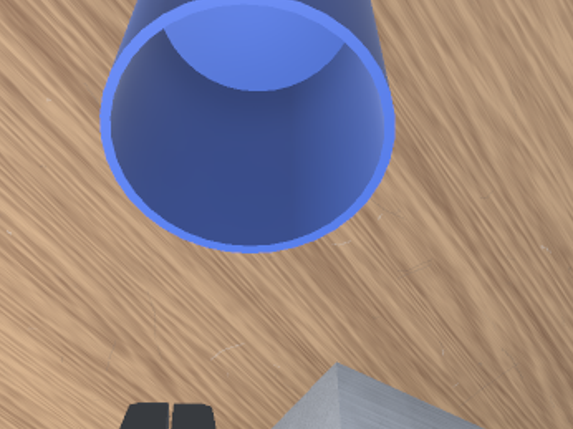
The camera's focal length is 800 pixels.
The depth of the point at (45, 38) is 33 cm.
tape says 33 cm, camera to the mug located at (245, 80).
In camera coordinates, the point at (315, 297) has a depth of 40 cm.
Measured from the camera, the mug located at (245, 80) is 33 cm away.
